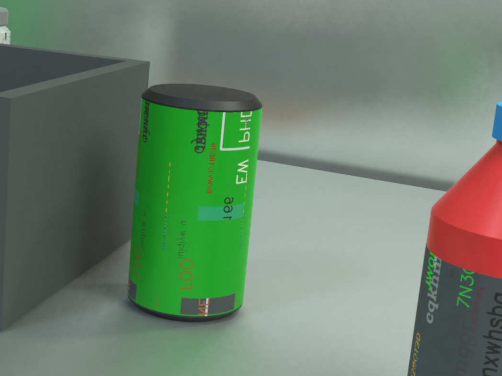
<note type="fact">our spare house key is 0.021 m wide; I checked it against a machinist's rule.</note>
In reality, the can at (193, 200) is 0.064 m wide.
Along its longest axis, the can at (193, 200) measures 0.131 m.
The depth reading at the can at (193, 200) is 0.535 m.
